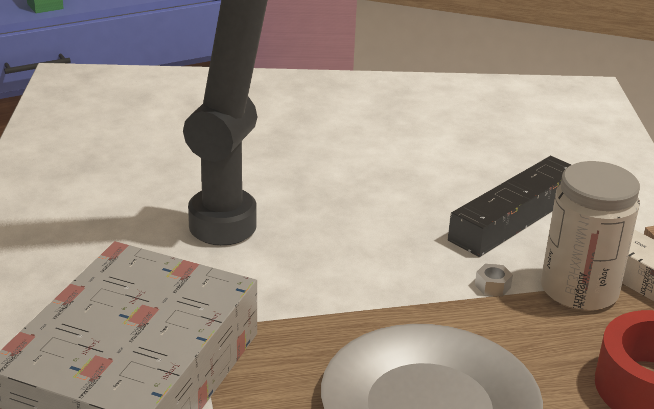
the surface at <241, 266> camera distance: 110.4 centimeters
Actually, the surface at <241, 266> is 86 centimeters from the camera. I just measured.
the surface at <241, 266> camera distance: 86 centimeters
